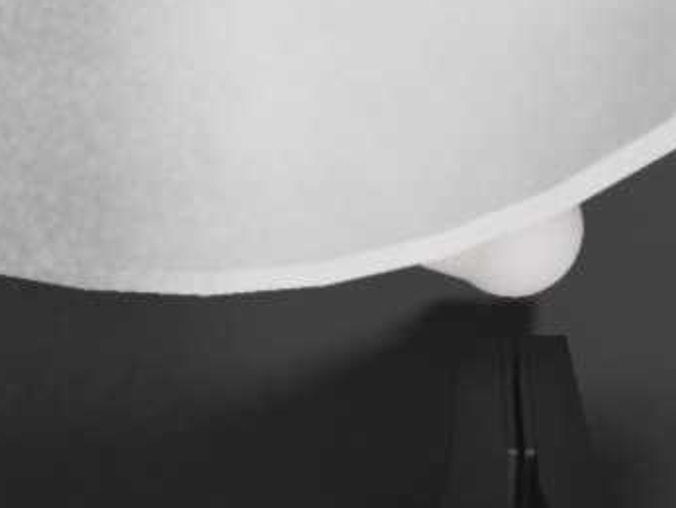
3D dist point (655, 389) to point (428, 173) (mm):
90
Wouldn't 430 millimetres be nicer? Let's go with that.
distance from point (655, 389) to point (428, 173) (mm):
90
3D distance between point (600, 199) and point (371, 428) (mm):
64
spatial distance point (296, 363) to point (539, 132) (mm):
90
